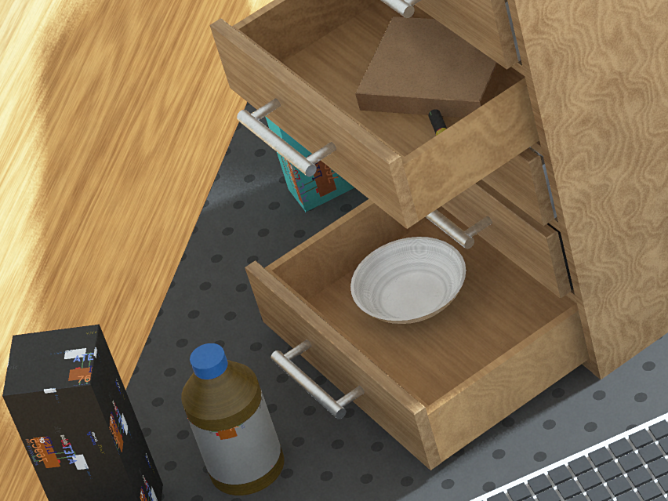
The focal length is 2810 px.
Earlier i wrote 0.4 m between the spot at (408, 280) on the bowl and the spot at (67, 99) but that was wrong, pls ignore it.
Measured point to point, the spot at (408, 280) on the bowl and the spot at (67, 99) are 0.5 m apart.
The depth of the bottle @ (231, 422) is 2.4 m.
